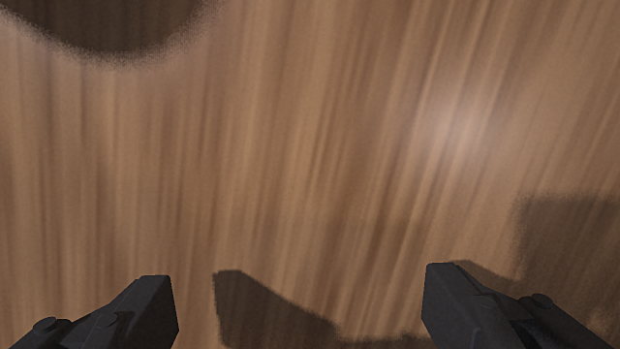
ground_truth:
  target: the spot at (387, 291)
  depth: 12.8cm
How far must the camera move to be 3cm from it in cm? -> 9.8cm
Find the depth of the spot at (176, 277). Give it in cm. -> roughly 12.5cm
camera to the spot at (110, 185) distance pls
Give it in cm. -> roughly 11.4cm
